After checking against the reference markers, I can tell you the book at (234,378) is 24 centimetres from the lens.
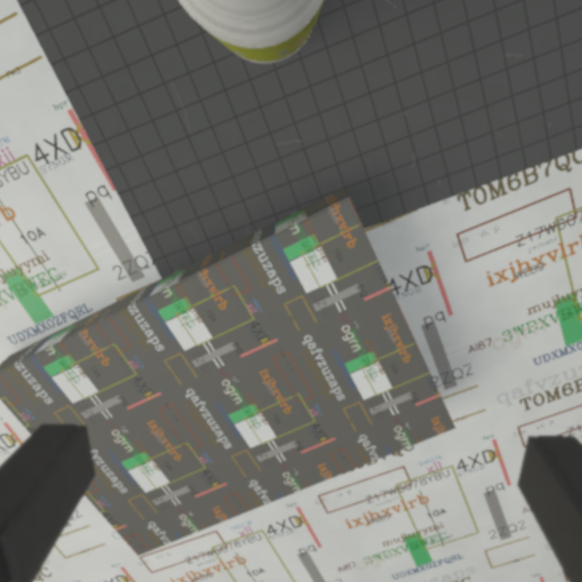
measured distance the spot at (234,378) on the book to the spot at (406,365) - 9 centimetres
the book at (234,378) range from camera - 24 centimetres
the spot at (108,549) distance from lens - 32 centimetres
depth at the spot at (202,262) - 23 centimetres
